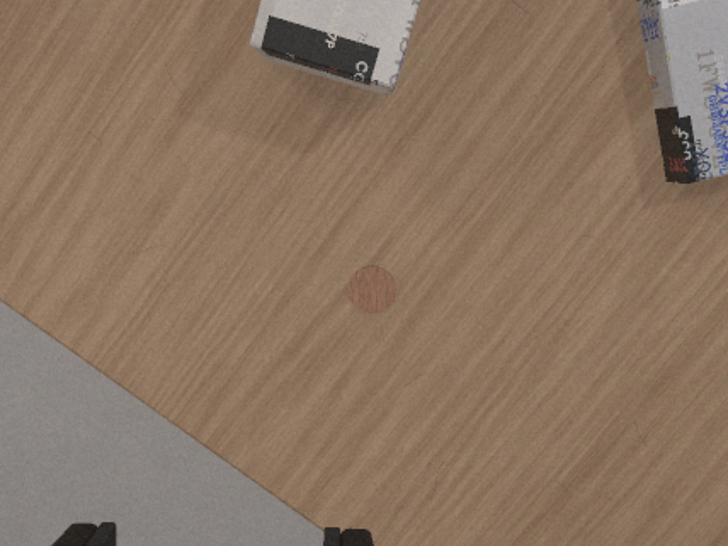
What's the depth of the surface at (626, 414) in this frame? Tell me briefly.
The camera sees the surface at (626, 414) at a depth of 378 mm.

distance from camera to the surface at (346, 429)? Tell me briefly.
The depth of the surface at (346, 429) is 379 mm.

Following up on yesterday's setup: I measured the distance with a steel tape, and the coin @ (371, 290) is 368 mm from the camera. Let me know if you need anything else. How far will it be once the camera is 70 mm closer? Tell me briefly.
That comes to 298 mm.

